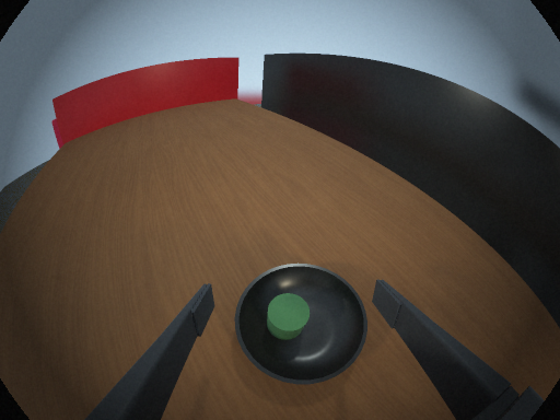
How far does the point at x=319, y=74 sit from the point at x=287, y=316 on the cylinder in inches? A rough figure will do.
30 inches
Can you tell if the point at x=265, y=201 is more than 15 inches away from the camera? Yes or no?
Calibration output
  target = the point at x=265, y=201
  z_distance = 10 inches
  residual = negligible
no
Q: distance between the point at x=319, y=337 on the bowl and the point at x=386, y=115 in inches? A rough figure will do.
22 inches
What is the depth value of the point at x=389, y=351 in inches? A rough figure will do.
5 inches
